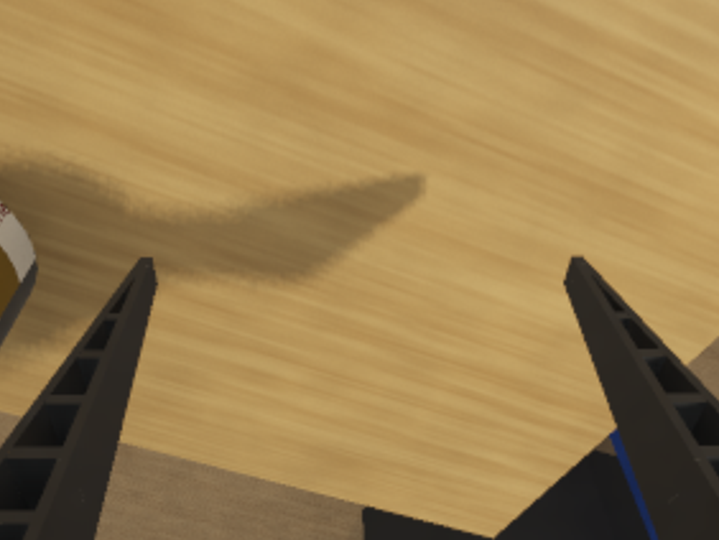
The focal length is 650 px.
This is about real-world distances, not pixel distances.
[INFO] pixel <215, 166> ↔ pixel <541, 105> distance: 10.4 cm
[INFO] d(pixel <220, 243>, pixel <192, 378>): 7.4 cm
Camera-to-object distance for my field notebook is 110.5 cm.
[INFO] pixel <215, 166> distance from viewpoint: 20.6 cm
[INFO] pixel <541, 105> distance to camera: 19.6 cm
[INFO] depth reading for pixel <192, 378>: 27.3 cm
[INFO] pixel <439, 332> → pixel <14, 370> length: 17.7 cm
